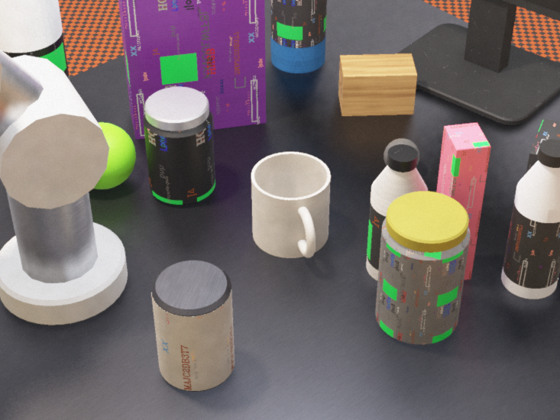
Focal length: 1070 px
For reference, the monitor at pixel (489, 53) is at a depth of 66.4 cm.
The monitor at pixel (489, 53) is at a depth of 66.4 cm.
